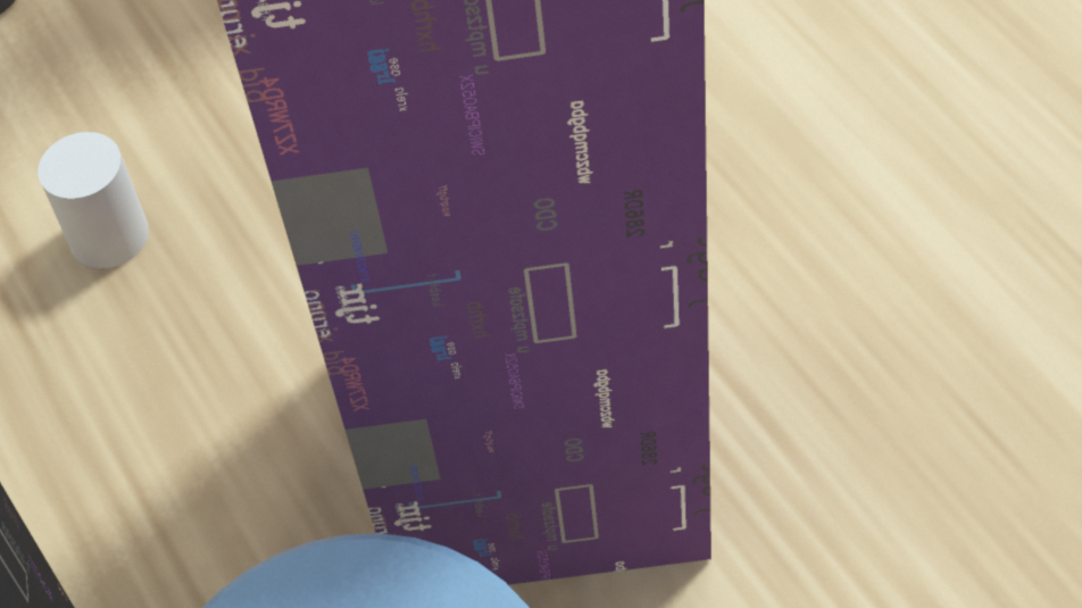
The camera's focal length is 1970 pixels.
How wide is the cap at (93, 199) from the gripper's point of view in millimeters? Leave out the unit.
18
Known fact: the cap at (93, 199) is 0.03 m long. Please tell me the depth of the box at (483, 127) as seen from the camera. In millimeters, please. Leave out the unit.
268
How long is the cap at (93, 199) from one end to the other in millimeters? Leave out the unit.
30
